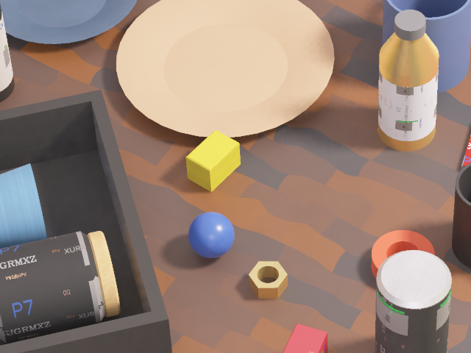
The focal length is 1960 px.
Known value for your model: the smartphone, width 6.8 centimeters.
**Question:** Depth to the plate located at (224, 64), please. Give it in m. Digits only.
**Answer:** 2.08

